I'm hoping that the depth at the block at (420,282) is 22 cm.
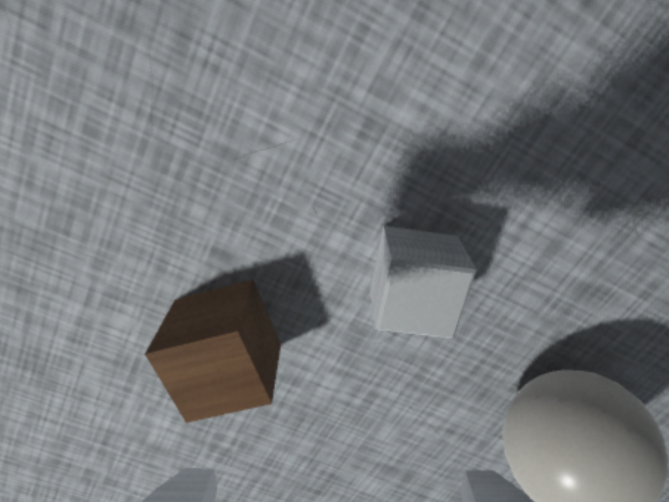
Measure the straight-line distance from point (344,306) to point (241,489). 14 cm
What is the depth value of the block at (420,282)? 17 cm
